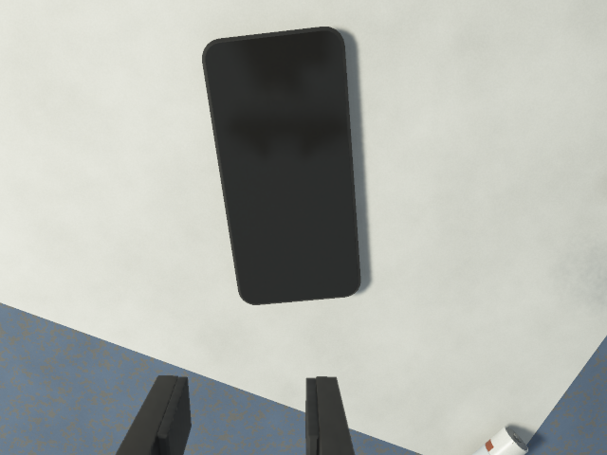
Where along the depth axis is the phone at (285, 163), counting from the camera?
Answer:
10.3 inches
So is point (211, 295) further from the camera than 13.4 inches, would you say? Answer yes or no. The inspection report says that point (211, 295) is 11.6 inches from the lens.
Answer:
No
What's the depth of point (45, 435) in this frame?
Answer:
12.9 inches
